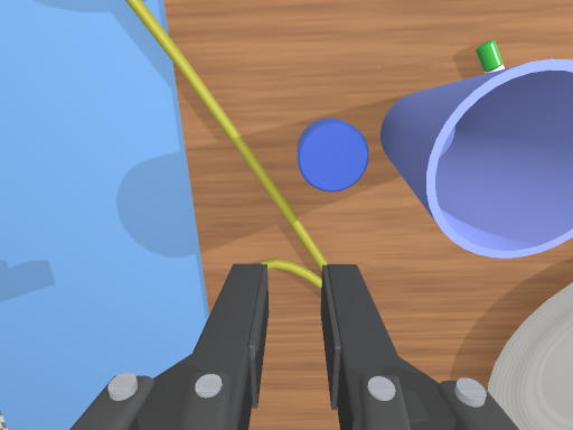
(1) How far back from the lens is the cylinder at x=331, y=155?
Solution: 18 centimetres
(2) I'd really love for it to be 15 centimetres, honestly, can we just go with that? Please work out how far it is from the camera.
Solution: 18 centimetres
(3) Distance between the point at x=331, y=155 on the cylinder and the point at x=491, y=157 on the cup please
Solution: 8 centimetres
